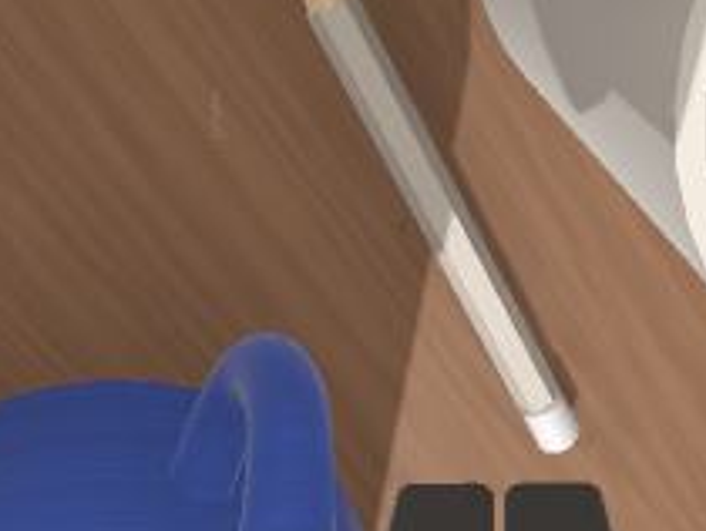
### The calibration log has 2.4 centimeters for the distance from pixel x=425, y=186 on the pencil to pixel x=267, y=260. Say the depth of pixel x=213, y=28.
That's 14.1 centimeters.

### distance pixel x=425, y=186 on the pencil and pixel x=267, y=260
I get 2.4 centimeters.

